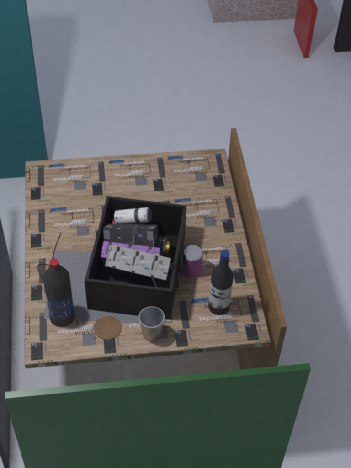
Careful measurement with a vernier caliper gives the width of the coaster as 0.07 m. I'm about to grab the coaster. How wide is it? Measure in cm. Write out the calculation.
Real span ≈ 7.0 cm, as given
No estimate is needed, so the answer is 7.0 cm.
